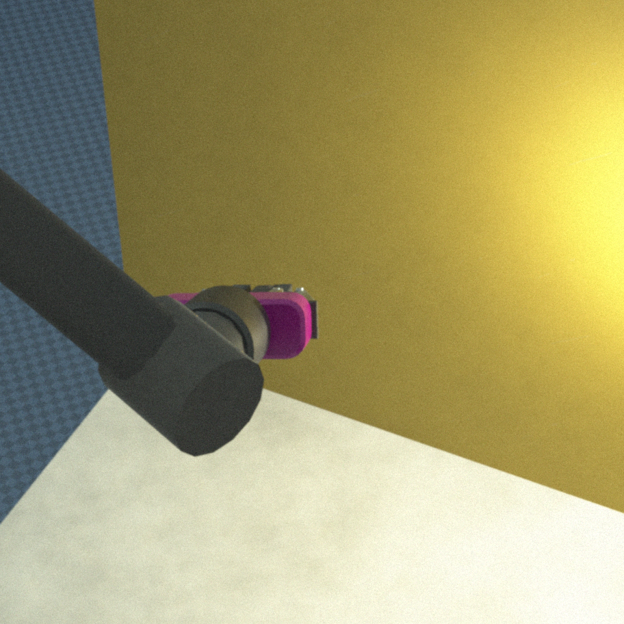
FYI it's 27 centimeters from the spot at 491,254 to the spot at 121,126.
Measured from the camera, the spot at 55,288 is 75.3 centimeters away.
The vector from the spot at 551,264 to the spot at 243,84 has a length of 22.5 centimeters.
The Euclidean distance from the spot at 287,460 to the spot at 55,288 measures 57.4 centimeters.
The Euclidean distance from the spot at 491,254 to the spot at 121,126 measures 27 centimeters.
